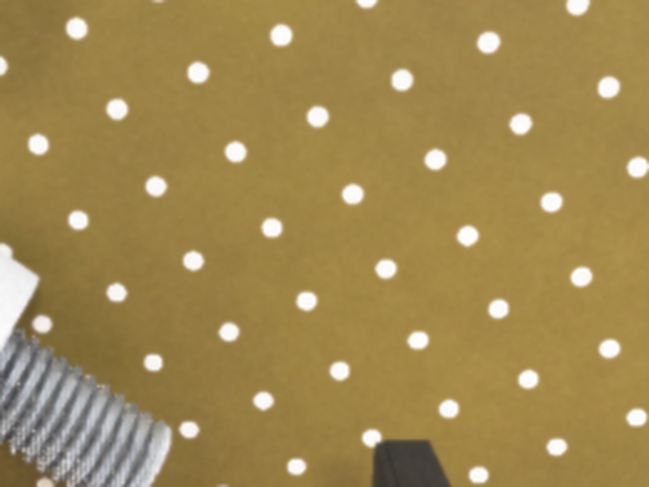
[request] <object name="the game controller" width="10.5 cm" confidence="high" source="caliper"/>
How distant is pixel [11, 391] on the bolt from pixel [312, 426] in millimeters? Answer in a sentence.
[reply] The distance is about 51 mm.
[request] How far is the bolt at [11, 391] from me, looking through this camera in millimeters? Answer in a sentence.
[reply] It's roughly 146 mm from the lens.
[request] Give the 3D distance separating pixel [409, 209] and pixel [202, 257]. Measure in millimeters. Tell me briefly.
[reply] Close to 32 mm.
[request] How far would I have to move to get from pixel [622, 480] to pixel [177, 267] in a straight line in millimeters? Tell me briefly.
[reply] ~81 mm
